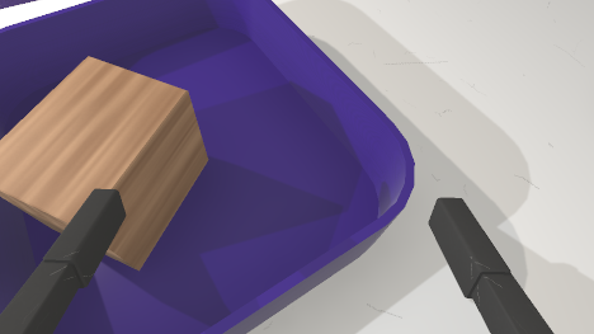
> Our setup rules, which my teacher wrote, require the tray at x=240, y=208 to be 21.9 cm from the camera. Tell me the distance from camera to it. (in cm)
~18.6 cm.
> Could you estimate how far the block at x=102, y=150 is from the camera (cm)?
~12.9 cm.
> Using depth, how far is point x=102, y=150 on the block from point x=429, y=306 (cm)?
~16.6 cm.
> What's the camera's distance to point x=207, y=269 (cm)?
~16.9 cm.
